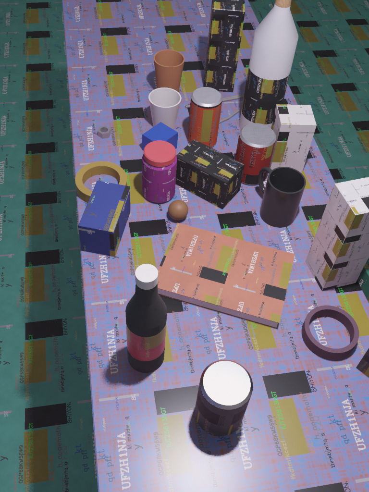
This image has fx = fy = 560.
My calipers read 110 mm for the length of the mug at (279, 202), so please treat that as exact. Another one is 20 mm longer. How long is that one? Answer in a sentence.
Going by the figure you gave, it's 130 mm.
